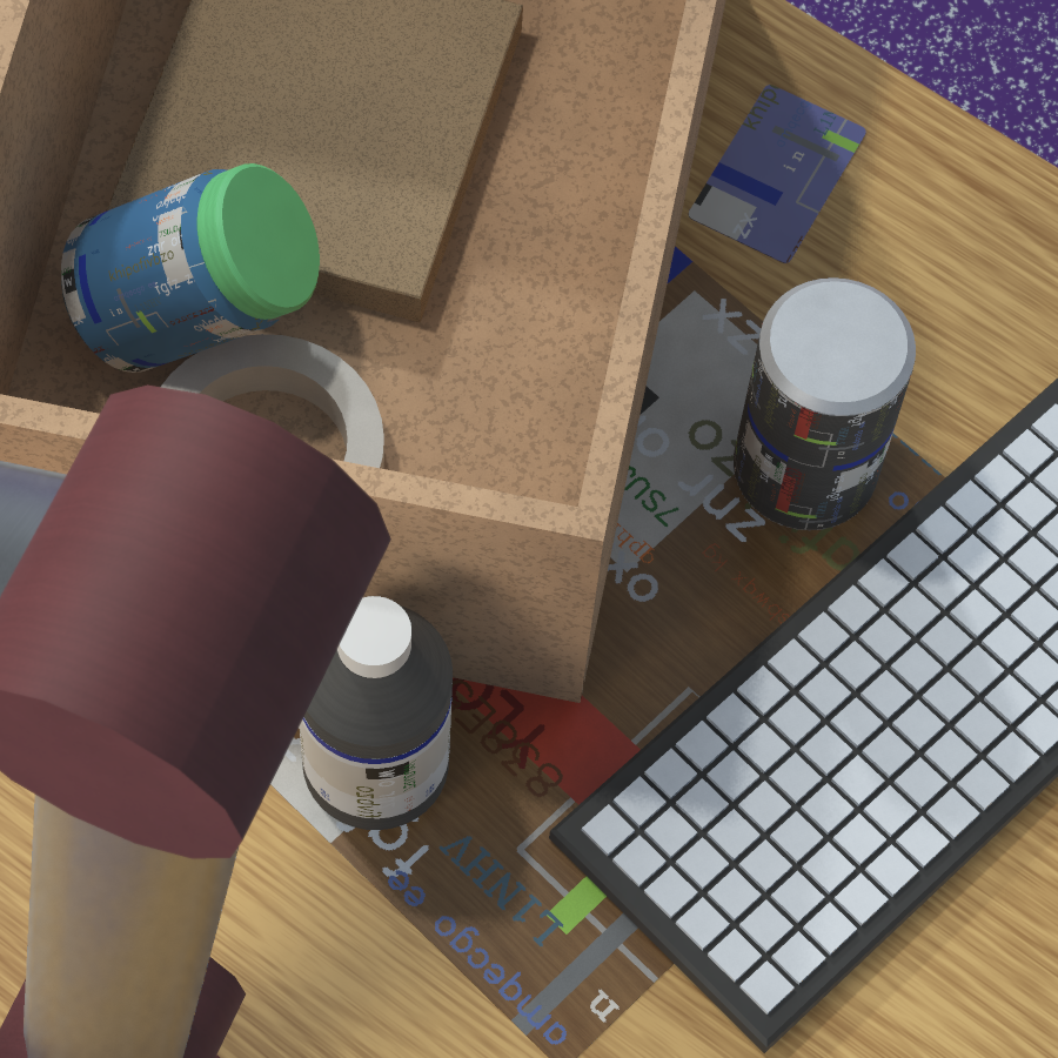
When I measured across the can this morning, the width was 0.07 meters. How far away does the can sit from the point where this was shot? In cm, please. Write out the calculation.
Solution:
Real span = 7.0 cm (from the question)
Opposite edges: (749, 386), (895, 422)
Span in pixels = sqrt((895 - 749)^2 + (422 - 386)^2) = 150 px
Focal length: about 3180 px
Depth = focal length * real span / span in pixels = 3180 * 7.0 / 150 = 148.4 cm
